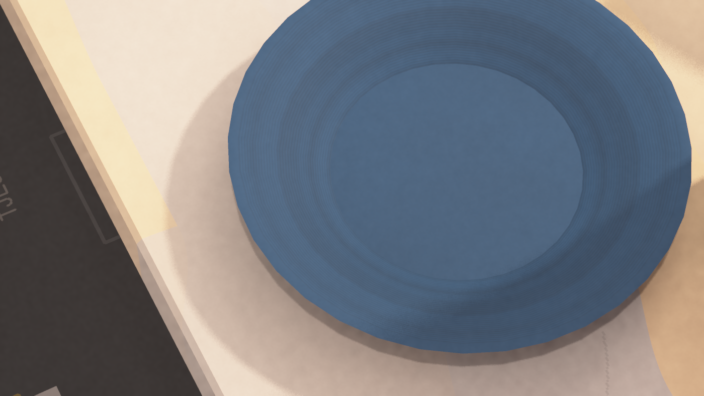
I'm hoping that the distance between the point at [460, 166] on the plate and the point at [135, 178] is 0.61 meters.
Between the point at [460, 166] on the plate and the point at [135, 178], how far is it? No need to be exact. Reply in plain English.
Straight-line distance, the point at [460, 166] on the plate to the point at [135, 178]: 0.1 meters.

